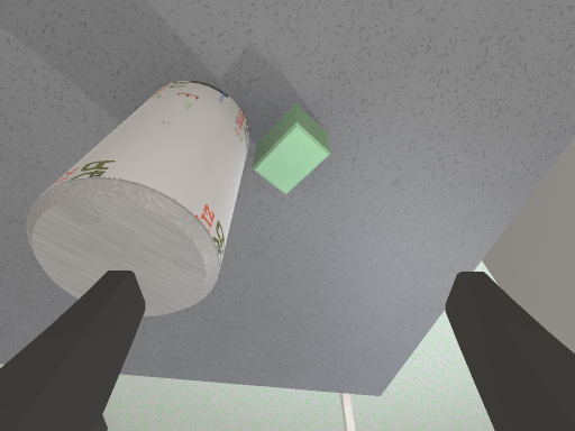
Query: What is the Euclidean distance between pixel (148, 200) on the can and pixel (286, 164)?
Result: Around 100 millimeters, point to point.
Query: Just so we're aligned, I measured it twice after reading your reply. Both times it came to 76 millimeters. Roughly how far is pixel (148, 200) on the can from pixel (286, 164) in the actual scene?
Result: No need to estimate: it's 76 millimeters.
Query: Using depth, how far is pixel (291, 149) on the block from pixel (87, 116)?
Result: Straight line: 103 millimeters.
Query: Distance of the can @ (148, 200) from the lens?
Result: The camera is 75 millimeters from the can @ (148, 200).
